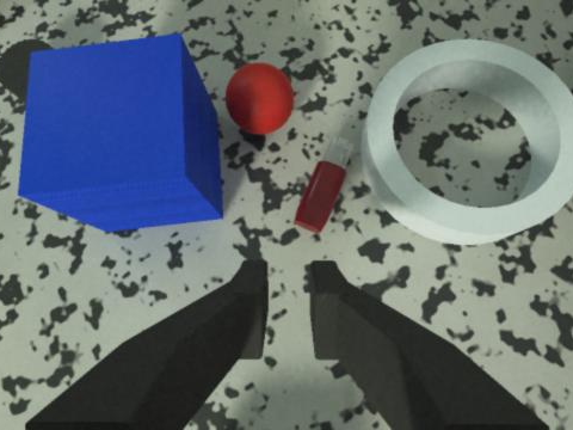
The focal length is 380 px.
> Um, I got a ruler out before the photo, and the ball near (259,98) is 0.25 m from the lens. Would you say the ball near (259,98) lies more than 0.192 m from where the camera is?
Yes.
